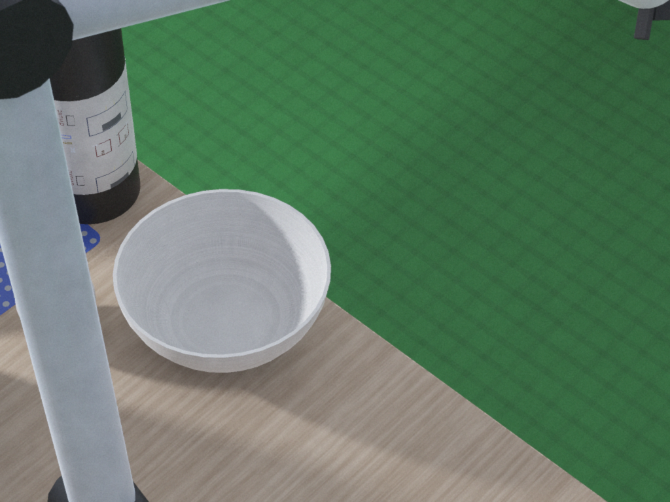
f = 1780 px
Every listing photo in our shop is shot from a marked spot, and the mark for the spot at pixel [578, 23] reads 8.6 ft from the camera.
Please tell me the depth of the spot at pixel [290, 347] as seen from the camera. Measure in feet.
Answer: 4.2 ft
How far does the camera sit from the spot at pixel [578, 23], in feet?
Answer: 8.6 ft
